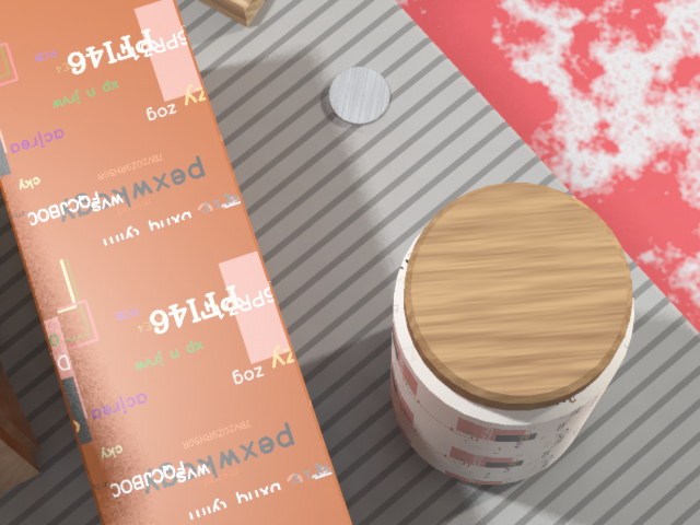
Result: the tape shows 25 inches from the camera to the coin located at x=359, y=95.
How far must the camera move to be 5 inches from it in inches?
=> 20 inches
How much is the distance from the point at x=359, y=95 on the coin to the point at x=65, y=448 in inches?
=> 6.2 inches
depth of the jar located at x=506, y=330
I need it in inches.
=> 18.8 inches
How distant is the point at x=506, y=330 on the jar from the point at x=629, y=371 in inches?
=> 5.7 inches
